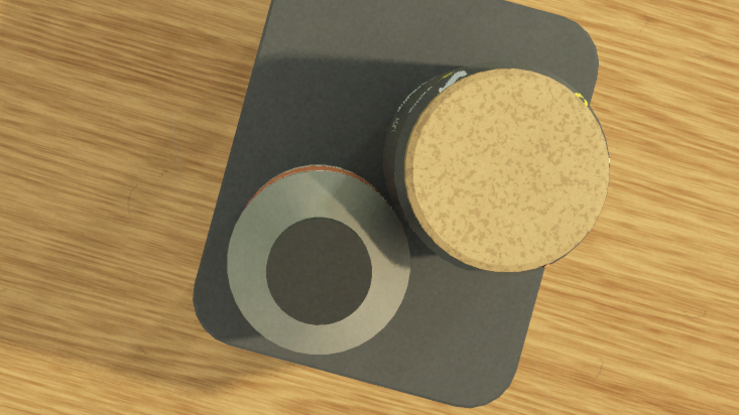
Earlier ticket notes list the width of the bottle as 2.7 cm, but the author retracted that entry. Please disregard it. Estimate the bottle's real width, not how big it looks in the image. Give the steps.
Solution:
Distance from the camera: about 70.2 cm
Edges: (248, 321), (386, 202)
Size in the image = sqrt((386 - 248)^2 + (321 - 202)^2) = 182 px
Focal length: about 2370 px
Real size = distance from the camera * size in the image / focal length = 70.2 * 182 / 2370 = 5.4 cm
